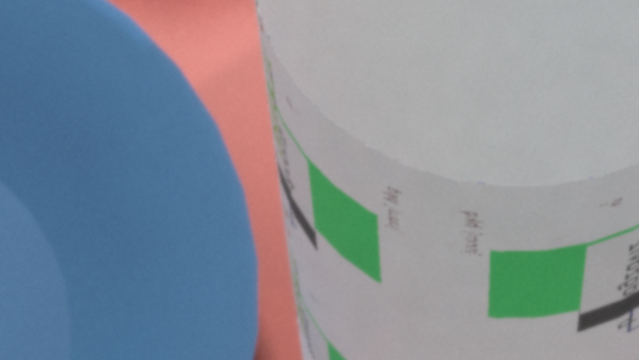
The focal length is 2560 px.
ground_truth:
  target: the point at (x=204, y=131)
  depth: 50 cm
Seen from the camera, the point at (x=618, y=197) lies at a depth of 35.8 cm.
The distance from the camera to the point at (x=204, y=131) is 50 cm.
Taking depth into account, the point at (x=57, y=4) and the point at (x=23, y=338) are 6.8 cm apart.
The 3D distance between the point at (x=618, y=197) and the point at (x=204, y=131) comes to 15.7 cm.
